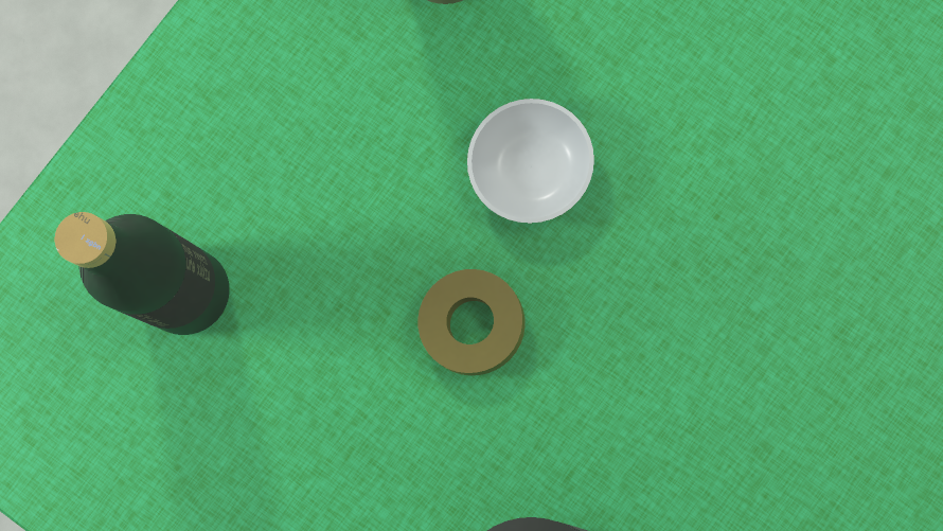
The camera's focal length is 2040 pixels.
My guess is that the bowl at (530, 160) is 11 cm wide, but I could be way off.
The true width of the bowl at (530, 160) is 9 cm.
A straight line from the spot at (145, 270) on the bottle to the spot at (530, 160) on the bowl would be 29 cm long.
